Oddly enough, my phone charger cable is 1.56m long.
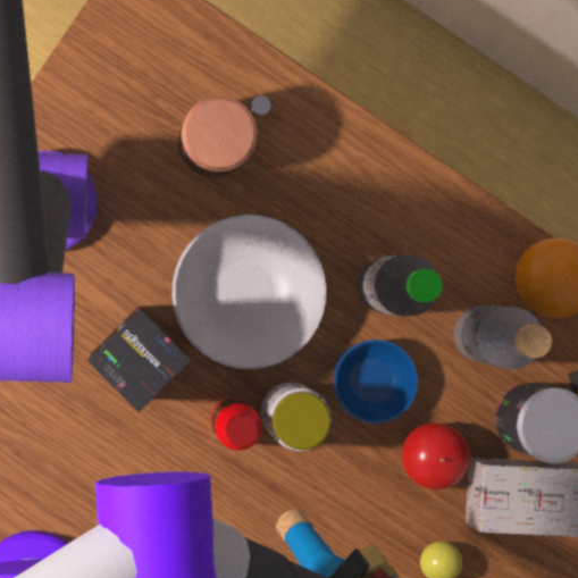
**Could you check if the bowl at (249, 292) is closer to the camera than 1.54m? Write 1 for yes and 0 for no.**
0

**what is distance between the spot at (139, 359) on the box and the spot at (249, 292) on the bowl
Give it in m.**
0.23m

